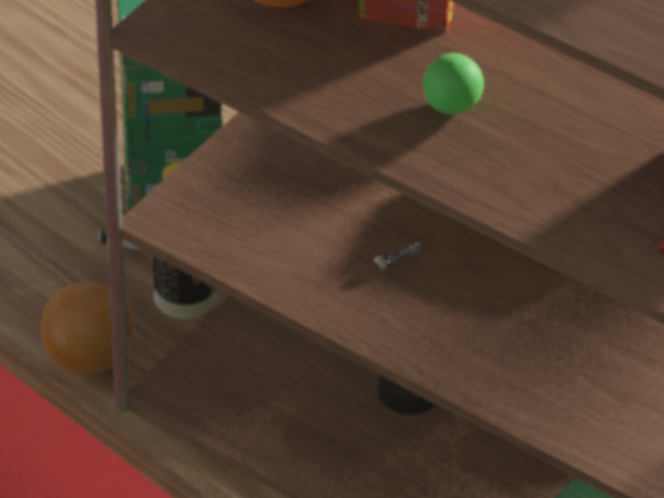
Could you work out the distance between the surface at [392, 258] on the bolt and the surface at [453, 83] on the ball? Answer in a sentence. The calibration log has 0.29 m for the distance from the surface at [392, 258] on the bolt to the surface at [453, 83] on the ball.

Measured in 3D, the distance from the surface at [392, 258] on the bolt to the surface at [453, 83] on the ball is 0.29 m.

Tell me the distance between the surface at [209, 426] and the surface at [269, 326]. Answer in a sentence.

Measured in 3D, the distance from the surface at [209, 426] to the surface at [269, 326] is 0.15 m.

